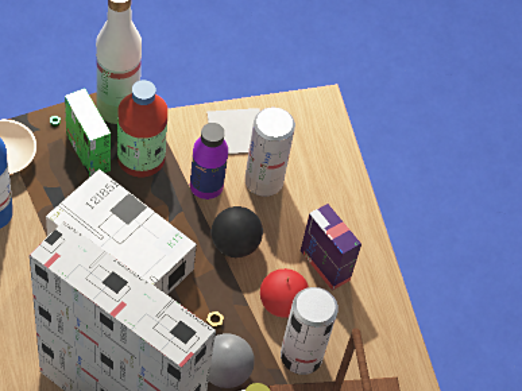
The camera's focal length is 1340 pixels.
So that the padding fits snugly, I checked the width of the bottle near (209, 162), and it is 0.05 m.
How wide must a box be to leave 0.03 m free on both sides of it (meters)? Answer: 0.11 m
